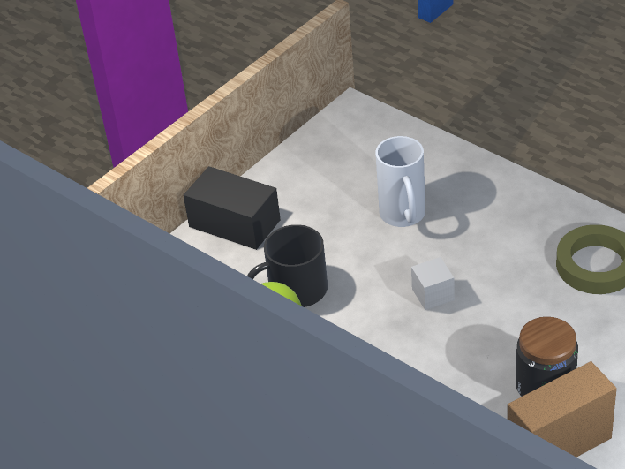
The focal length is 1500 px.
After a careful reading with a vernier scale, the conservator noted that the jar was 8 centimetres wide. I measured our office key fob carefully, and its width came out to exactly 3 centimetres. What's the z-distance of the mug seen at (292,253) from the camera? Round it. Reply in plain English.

It's 218 centimetres away.

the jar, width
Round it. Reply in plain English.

8 centimetres

